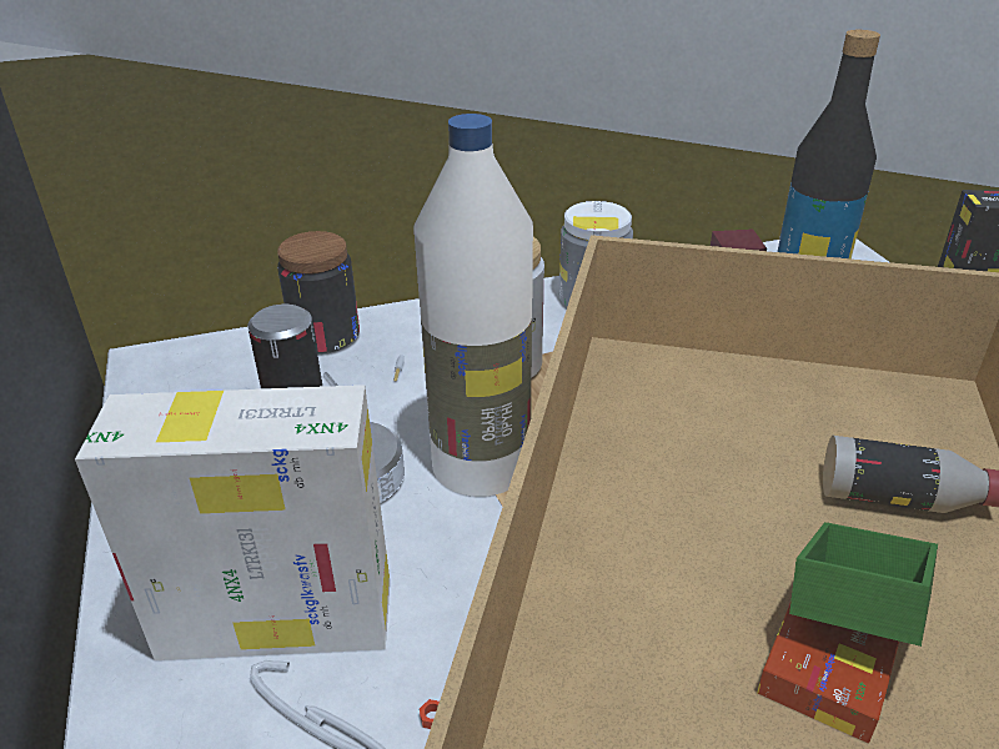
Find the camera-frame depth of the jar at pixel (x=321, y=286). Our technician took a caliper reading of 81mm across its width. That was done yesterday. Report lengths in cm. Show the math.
True size = 8.1 cm (as stated)
Opposite edges: (283, 298), (354, 286)
Size in pixels = sqrt((354 - 283)**2 + (298 - 286)**2) = 72 px
Focal length ~ 860 px
Depth = focal length * true size / size in pixels = 860 * 8.1 / 72 = 96.8 cm
